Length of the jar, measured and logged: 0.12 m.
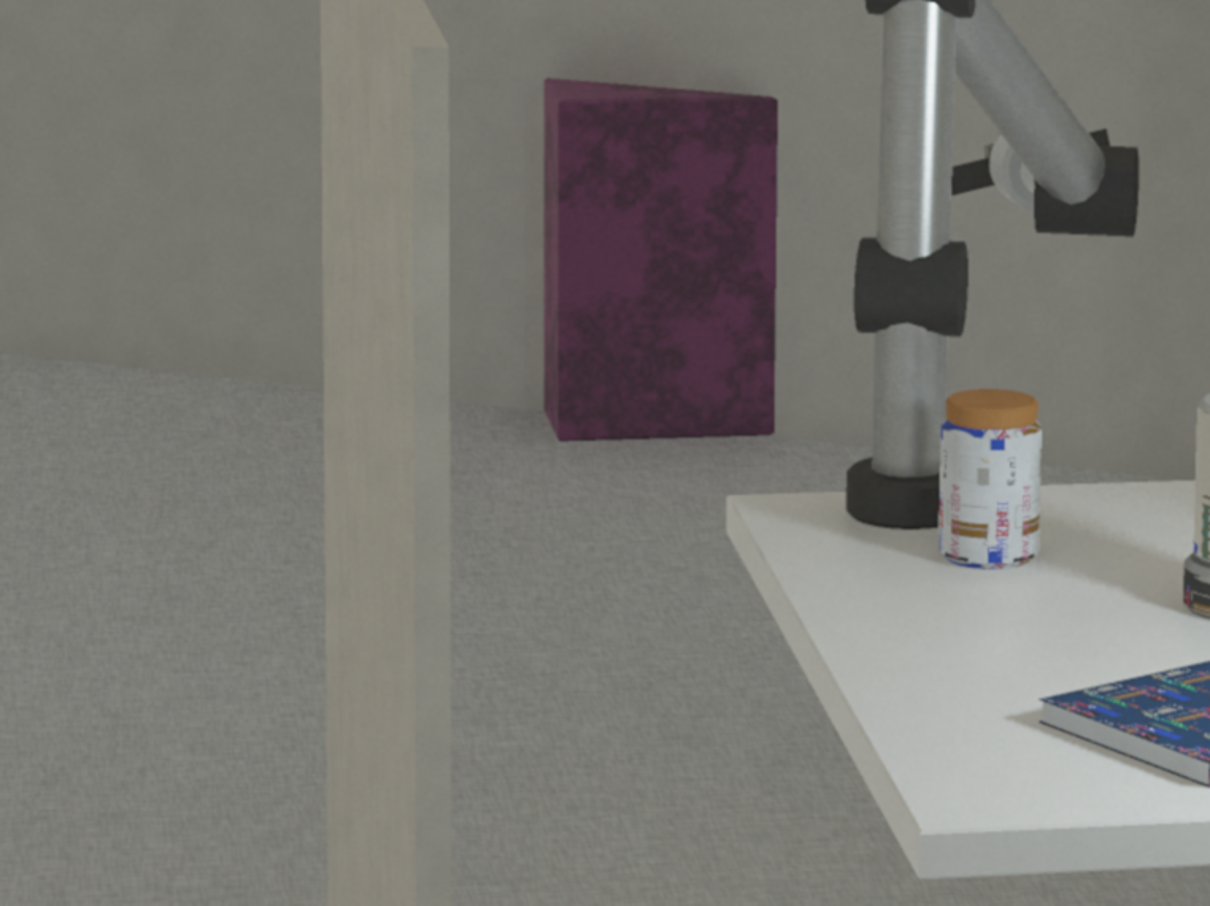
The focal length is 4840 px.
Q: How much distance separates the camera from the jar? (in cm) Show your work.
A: True span = 12.0 cm, as given
Edges: (988, 569), (992, 389)
Span in the image = sqrt((992 - 988)**2 + (569 - 389)**2) = 180 px
Depth = focal length * true span / span in the image = 4840 * 12.0 / 180 = 322.7 cm
